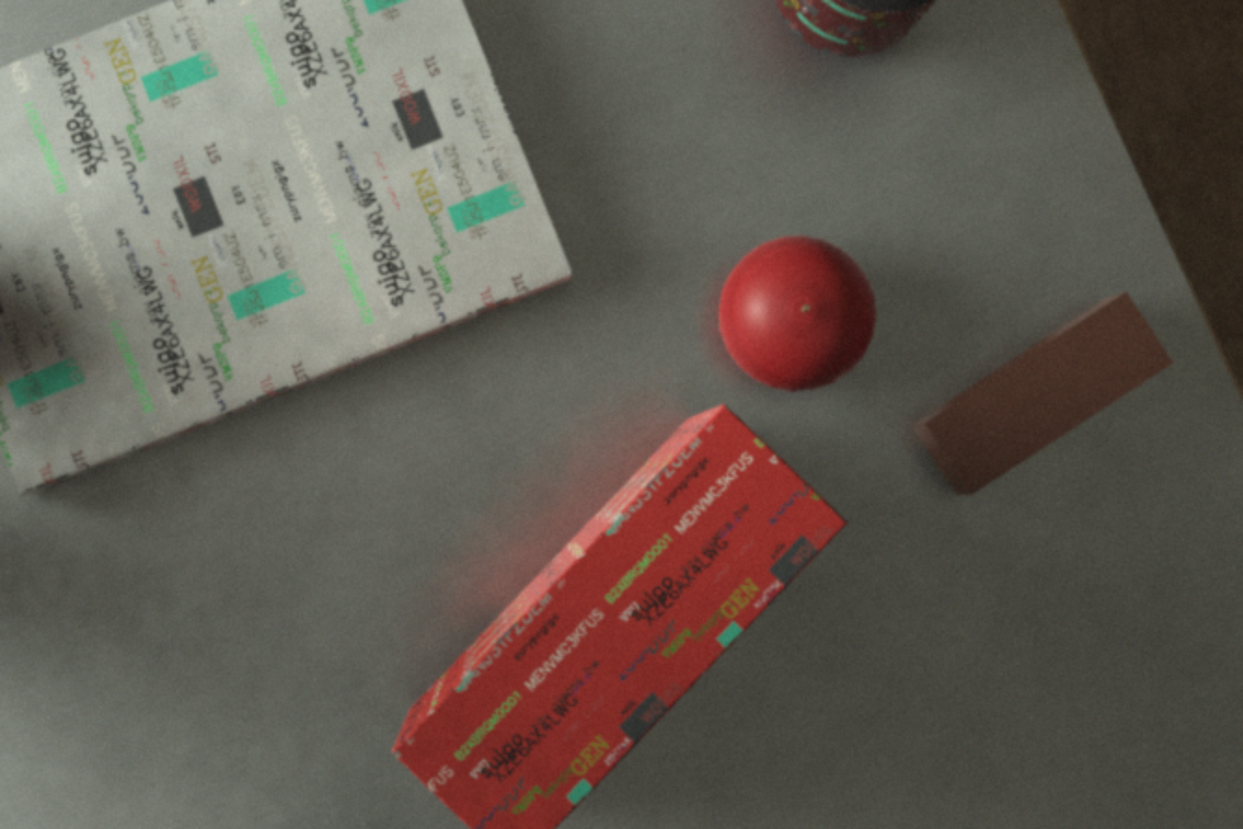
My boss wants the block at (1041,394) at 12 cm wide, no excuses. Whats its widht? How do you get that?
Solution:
Distance from the camera ≈ 117.9 cm
Edge pixels: (1018, 357), (1067, 432)
Size in the image = √((1067 − 1018)² + (432 − 357)²) = 90 px
Focal length ≈ 2930 px
Physical size = distance from the camera × size in the image ÷ focal length = 117.9 × 90 ÷ 2930 = 3.6 cm
